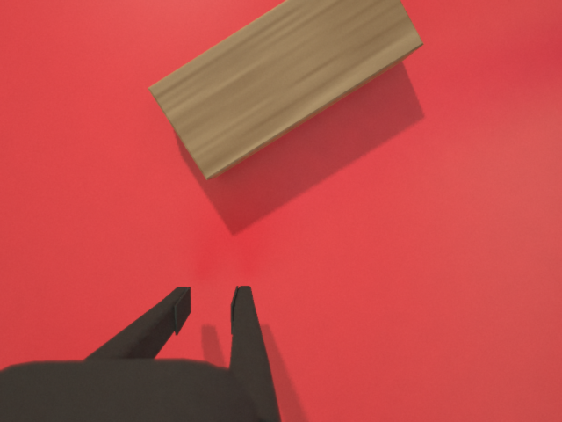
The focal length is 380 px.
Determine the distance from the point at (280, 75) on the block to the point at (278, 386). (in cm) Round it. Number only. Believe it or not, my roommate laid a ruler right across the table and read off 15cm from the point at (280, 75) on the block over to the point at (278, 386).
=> 15
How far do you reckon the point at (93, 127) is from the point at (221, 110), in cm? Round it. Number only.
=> 7
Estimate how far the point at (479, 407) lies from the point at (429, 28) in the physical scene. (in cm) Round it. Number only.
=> 19
